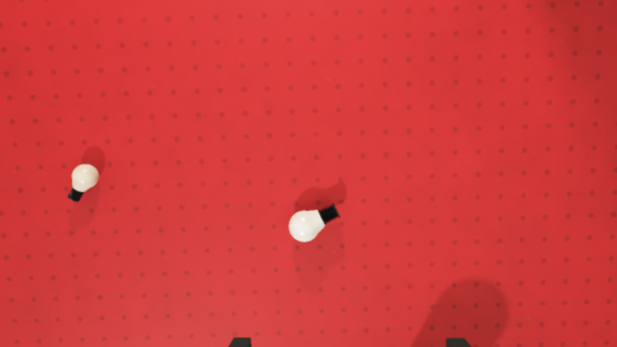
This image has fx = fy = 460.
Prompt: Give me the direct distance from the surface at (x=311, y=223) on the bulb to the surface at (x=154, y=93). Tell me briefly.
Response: Roughly 0.2 m.

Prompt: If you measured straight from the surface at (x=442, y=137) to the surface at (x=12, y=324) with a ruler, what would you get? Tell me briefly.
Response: Estimated: 0.487 m.

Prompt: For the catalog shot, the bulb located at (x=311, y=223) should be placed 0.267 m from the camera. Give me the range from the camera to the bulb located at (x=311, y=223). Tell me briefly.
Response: 0.439 m, roughly.

